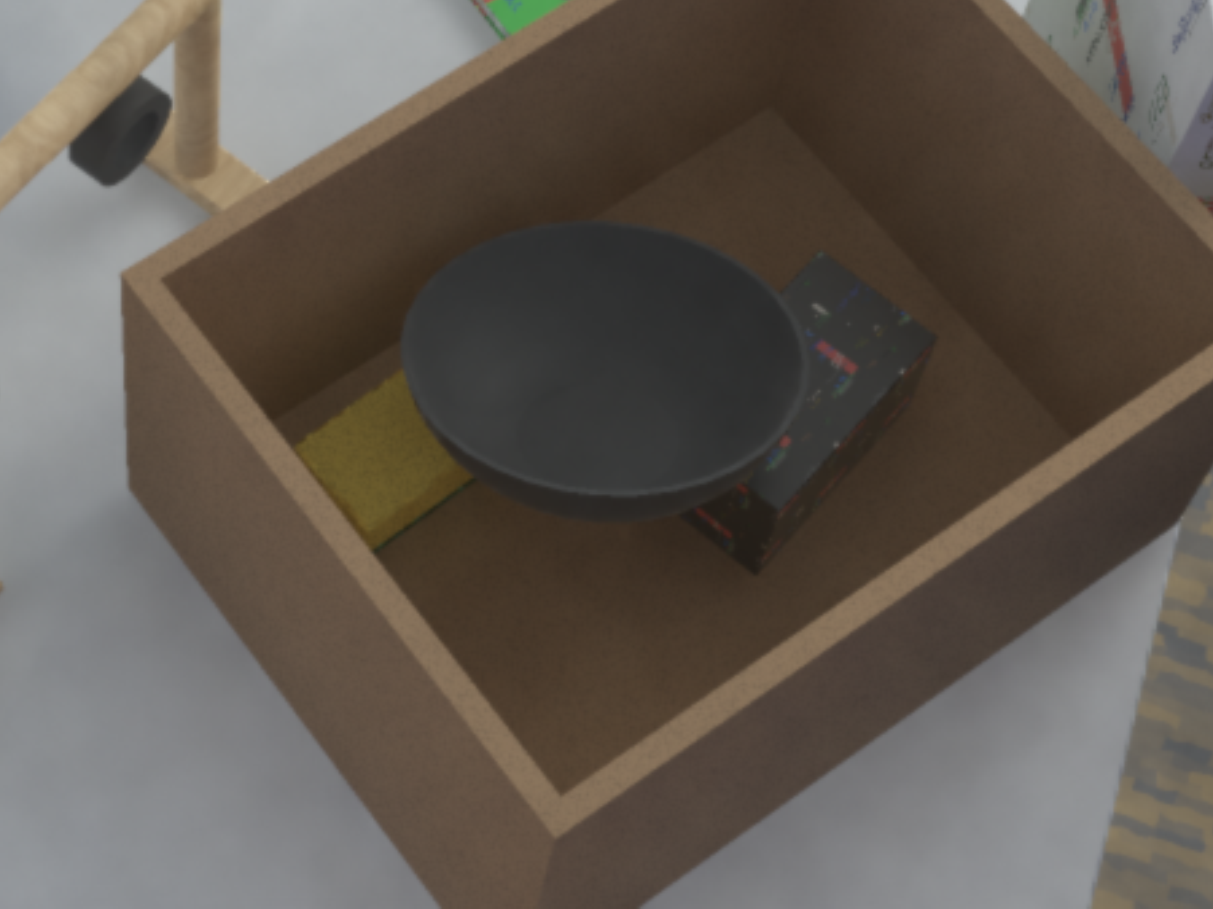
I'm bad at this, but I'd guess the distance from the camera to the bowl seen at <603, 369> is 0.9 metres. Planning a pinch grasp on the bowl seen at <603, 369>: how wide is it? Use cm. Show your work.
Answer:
Depth ≈ 151.9 cm
Edges: (404, 371), (808, 371)
Span in pixels = 808 − 404 = 404 px
Focal length ≈ 3390 px
Real span = depth × span in pixels / focal length = 151.9 × 404 / 3390 = 18.1 cm
